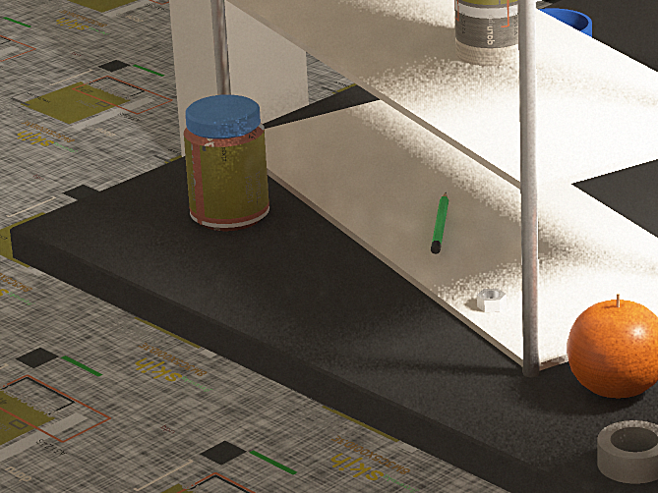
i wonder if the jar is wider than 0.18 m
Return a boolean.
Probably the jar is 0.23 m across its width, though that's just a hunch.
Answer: False
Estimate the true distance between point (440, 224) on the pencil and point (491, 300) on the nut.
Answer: Approx. 0.14 m
